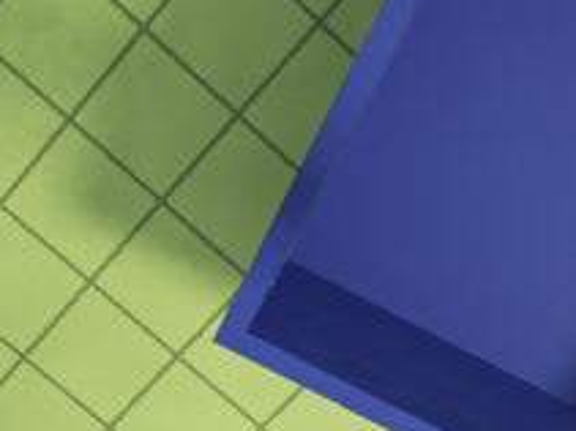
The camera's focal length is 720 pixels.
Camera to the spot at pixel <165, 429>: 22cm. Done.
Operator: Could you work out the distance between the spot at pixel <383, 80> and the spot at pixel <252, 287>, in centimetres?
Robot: 6.8
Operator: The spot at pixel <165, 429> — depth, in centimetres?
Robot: 22
